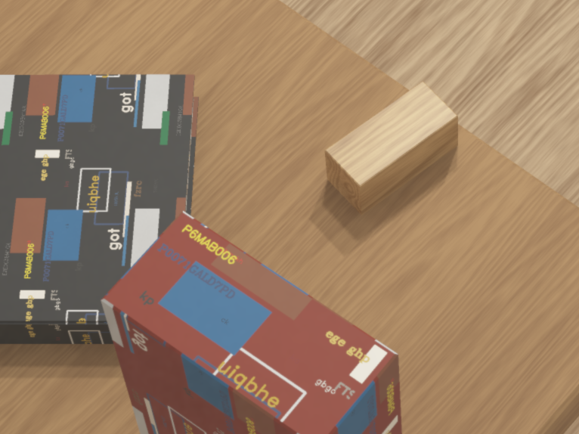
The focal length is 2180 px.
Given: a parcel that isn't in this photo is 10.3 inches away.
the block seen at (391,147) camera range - 35.6 inches
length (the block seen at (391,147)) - 2.3 inches
